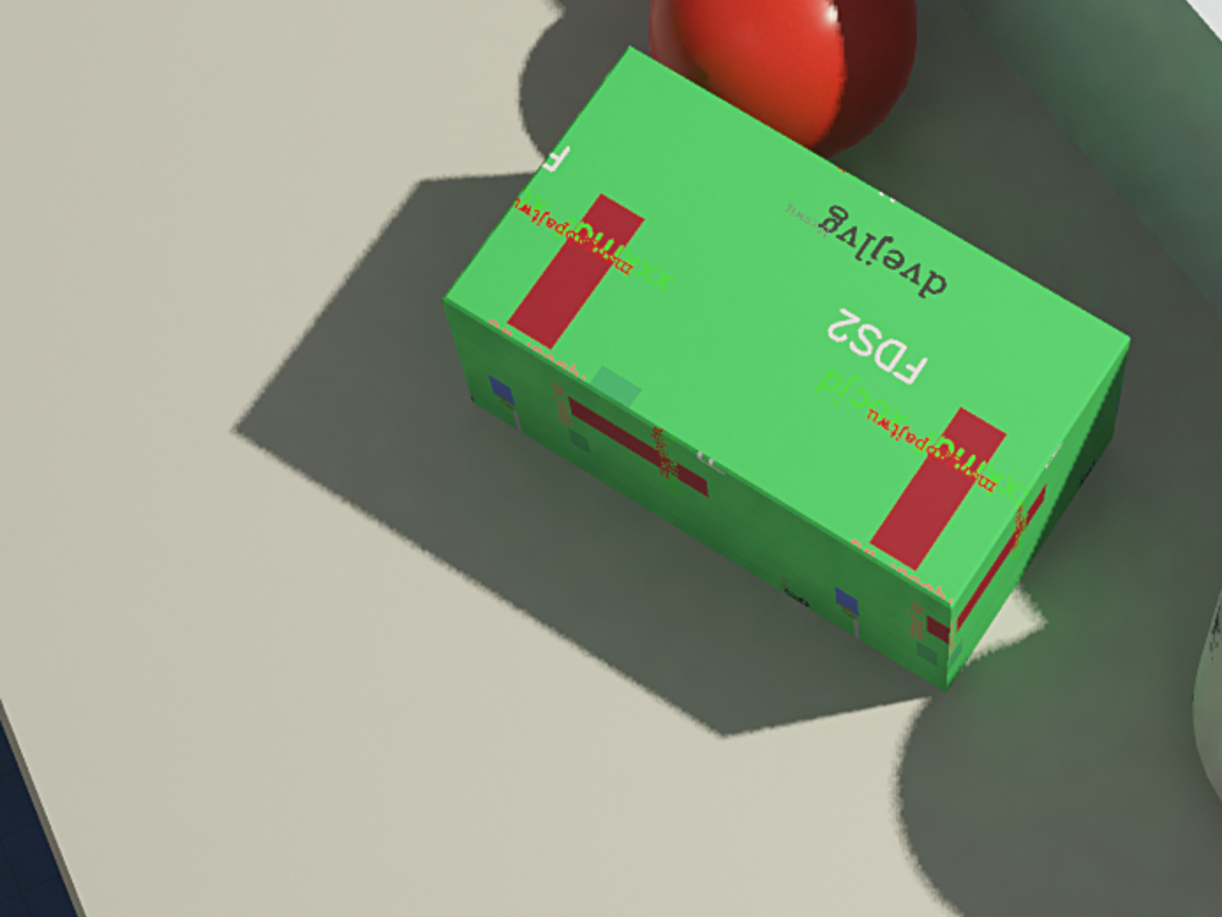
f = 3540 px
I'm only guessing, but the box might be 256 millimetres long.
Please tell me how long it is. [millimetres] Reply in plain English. Roughly 142 millimetres.
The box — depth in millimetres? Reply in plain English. Roughly 773 millimetres from the viewpoint.
